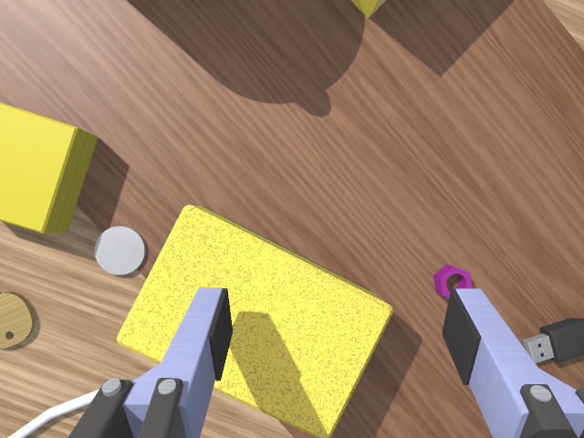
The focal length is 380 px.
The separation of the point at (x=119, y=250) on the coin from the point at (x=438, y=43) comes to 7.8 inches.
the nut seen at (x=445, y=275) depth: 7.8 inches
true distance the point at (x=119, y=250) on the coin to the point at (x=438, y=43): 7.8 inches
